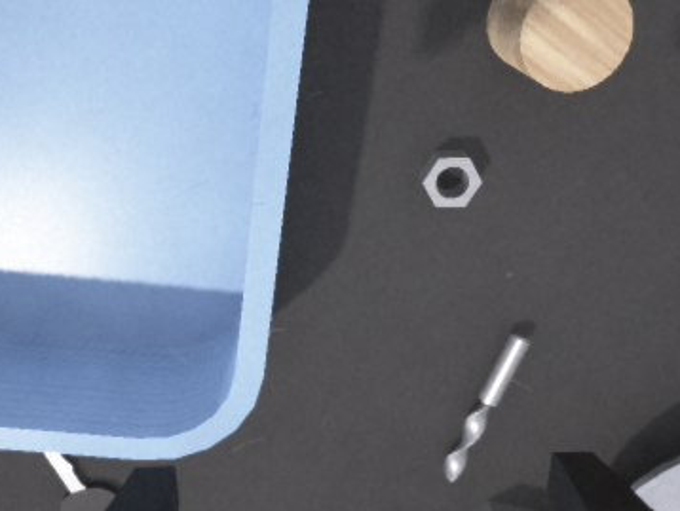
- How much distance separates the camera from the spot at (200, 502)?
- 276 millimetres
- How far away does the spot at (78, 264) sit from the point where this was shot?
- 226 millimetres
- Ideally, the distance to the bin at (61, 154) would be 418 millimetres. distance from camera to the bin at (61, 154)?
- 210 millimetres
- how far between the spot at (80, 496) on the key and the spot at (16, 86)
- 157 millimetres
